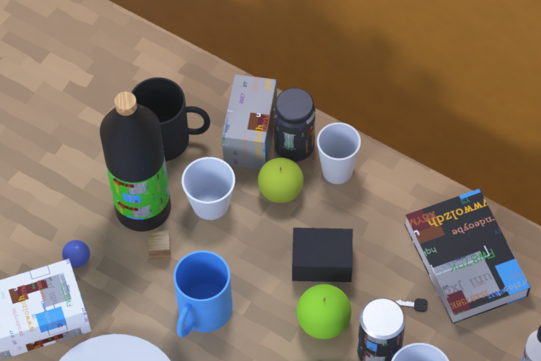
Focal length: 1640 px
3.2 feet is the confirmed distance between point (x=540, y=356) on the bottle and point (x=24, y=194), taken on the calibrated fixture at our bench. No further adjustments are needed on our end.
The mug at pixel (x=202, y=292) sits 9.4 feet from the camera.
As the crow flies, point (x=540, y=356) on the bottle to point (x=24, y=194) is 3.2 feet.
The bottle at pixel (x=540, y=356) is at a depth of 8.8 feet.
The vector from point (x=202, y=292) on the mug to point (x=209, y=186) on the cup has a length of 0.7 feet.
